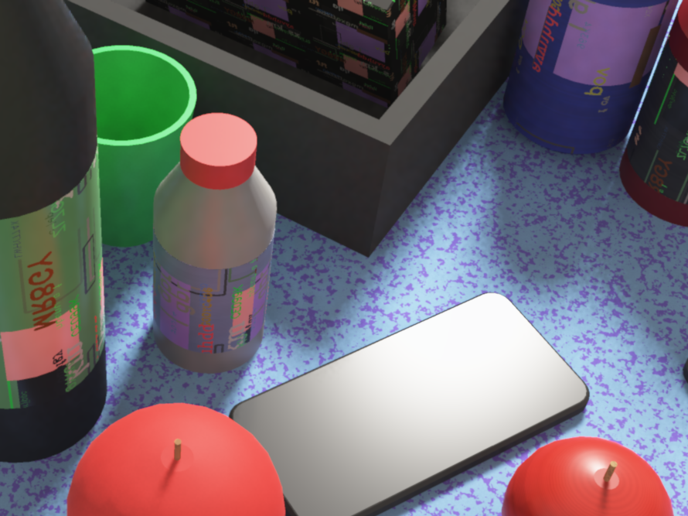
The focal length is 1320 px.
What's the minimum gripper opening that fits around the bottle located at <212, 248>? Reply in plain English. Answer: About 0.05m across.
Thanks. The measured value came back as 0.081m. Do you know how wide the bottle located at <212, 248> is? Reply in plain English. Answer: 0.081m
